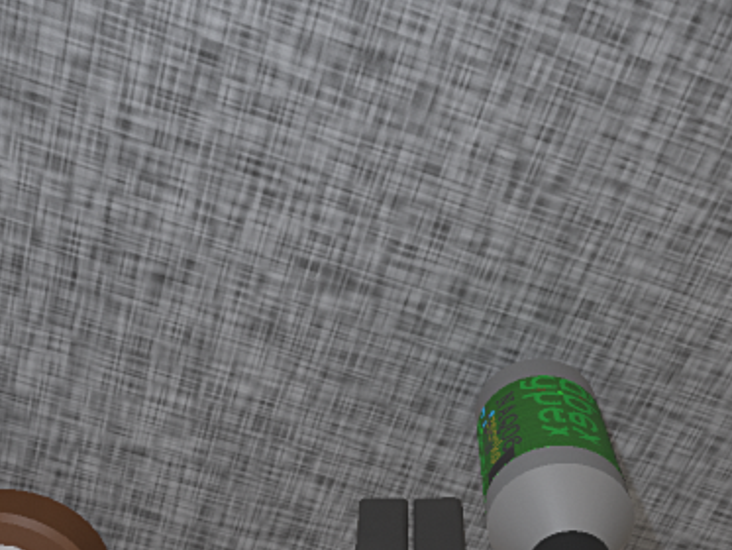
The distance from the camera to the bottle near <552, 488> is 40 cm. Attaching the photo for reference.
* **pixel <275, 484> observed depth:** 55 cm.
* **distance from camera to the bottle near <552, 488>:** 40 cm.
